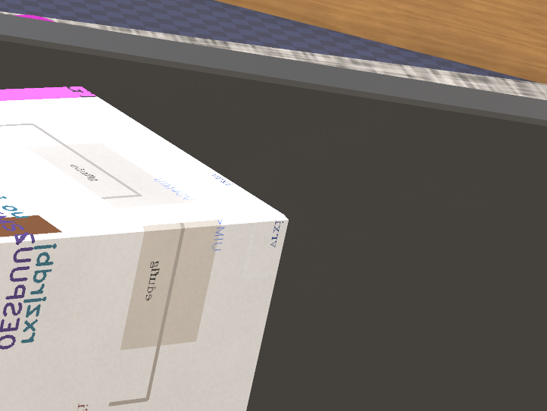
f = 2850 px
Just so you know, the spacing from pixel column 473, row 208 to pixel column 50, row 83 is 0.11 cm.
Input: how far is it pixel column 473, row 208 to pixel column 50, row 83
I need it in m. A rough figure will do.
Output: It looks closer to 0.11 meters, so I'd double-check that 0.11 cm.
